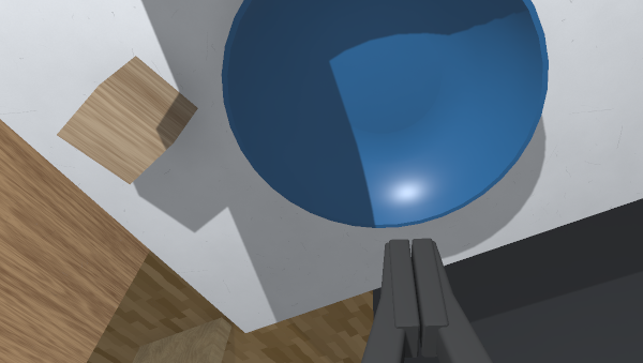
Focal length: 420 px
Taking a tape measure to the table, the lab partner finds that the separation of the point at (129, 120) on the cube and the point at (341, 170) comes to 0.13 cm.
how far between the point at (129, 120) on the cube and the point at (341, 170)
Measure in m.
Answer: 0.13 cm can't be right. It looks like about 0.129 m.
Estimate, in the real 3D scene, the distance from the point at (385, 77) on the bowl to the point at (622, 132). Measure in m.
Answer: Approximately 0.172 m.
